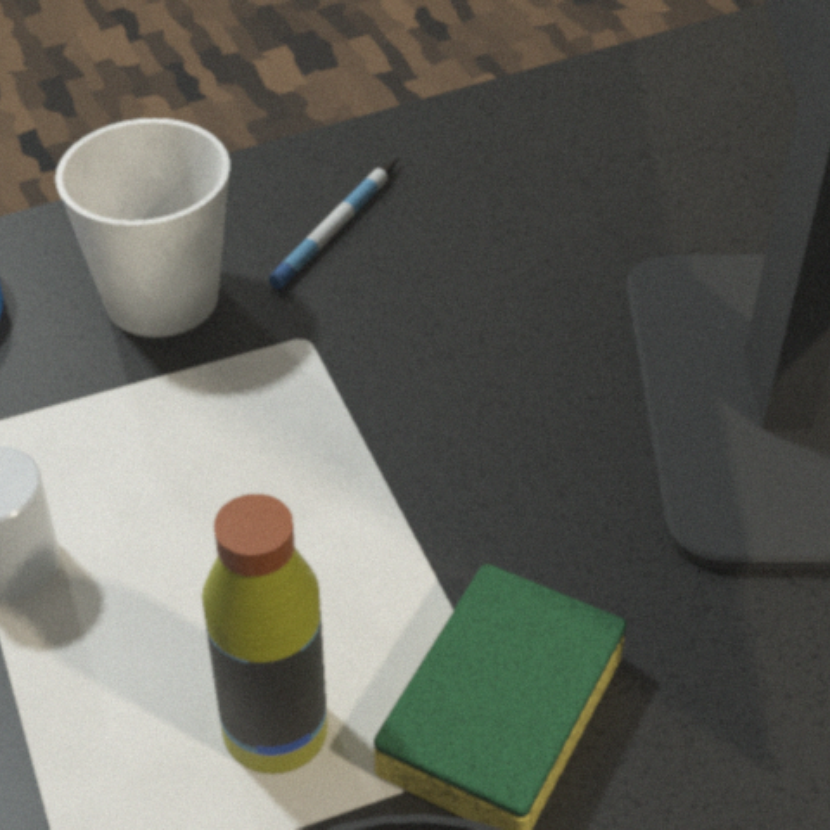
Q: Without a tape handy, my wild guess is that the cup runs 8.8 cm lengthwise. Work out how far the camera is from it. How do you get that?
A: Actual size: about 11.5 cm
Opposite edges: (123, 123), (202, 321)
Size in pixels = sqrt((202 - 123)^2 + (321 - 123)^2) = 213 px
Focal length: about 1560 px
Distance from the camera = focal length * actual size / size in pixels = 1560 * 11.5 / 213 = 84.2 cm
